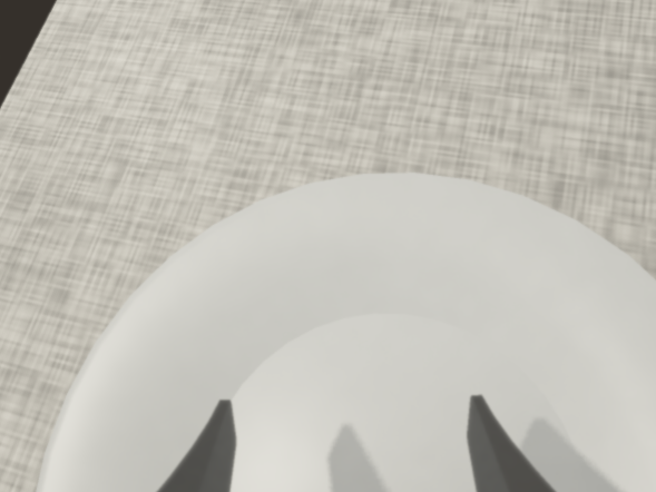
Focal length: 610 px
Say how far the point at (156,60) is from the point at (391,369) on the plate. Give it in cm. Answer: About 17.2 cm.
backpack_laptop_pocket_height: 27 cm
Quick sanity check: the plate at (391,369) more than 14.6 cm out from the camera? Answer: Yes.
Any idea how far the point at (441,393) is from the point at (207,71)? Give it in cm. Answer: About 16.6 cm.
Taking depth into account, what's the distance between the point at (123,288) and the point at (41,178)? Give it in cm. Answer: About 6.7 cm.
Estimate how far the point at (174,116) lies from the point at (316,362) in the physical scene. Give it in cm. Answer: About 12.4 cm.
